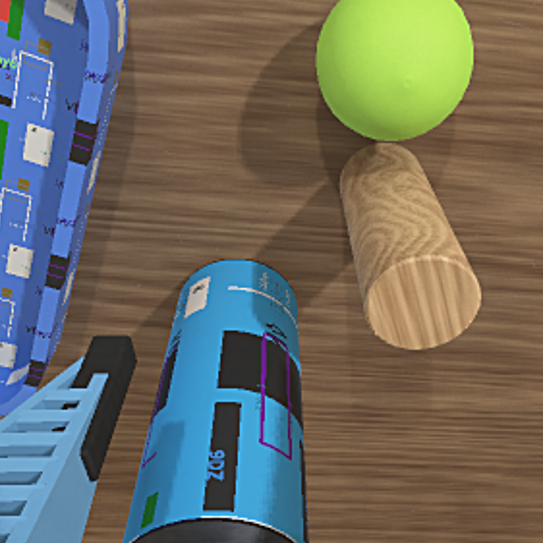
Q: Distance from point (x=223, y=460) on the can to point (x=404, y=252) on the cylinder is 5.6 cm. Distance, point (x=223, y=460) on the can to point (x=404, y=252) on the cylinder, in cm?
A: 5.6
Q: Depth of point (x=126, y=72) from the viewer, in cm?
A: 16
